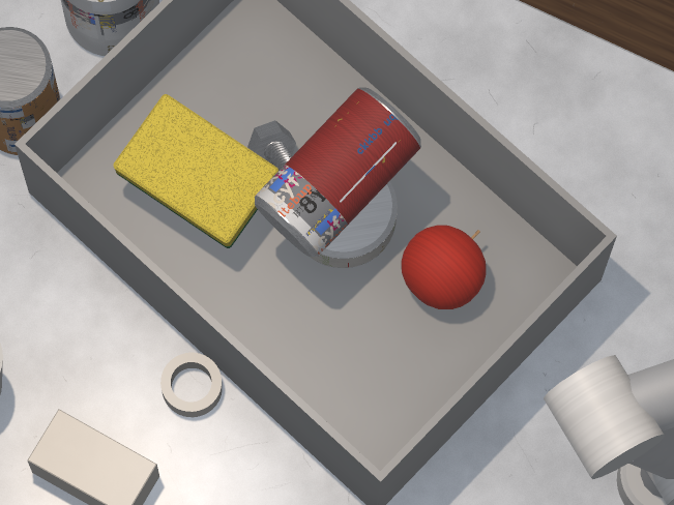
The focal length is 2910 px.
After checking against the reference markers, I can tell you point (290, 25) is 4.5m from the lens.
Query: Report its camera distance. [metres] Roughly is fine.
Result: 4.5m
